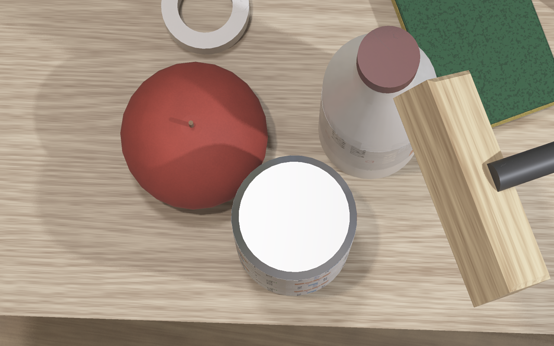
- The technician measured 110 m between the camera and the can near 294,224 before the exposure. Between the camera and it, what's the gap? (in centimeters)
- That 110 m doesn't fit this picture. I'd estimate 114.3 centimetres.
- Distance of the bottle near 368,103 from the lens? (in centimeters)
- 109.5 centimetres
